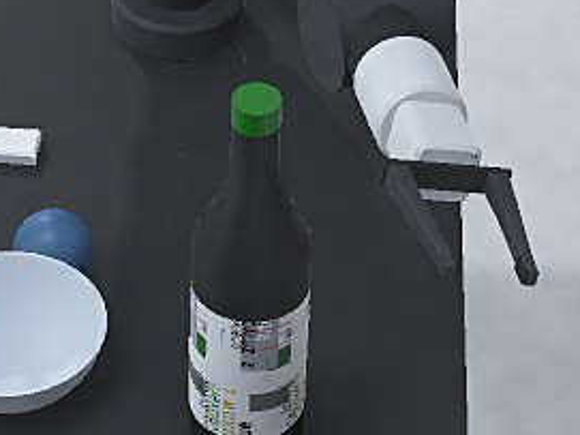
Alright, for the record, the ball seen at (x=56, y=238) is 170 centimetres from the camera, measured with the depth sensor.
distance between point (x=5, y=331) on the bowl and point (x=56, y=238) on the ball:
7 centimetres
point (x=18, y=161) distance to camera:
182 centimetres
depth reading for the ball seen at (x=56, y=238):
170 centimetres
